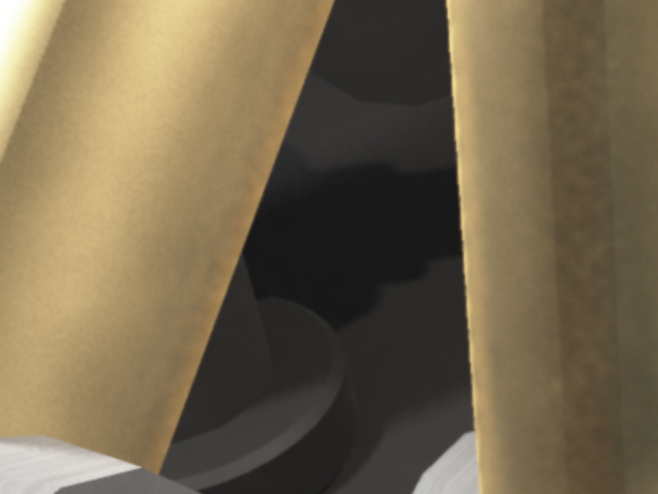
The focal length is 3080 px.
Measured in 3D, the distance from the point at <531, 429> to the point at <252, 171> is 21.9 centimetres.
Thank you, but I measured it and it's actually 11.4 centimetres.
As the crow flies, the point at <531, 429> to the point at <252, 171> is 11.4 centimetres.
